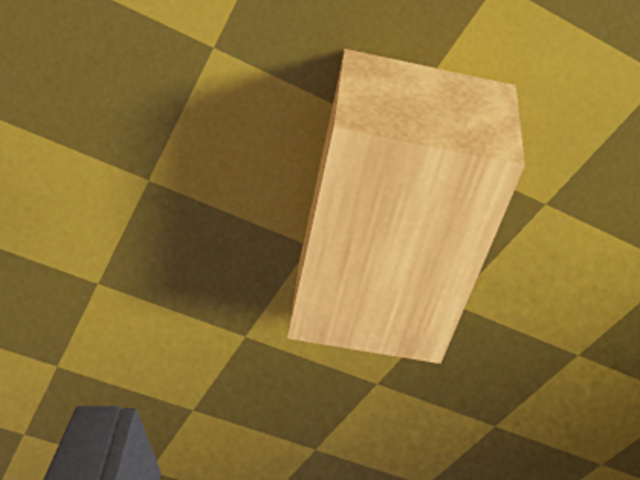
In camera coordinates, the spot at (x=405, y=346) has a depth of 0.216 meters.
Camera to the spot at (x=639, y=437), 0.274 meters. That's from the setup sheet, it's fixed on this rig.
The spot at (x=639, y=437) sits 0.274 meters from the camera.
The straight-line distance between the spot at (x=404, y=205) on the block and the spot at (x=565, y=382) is 0.11 meters.
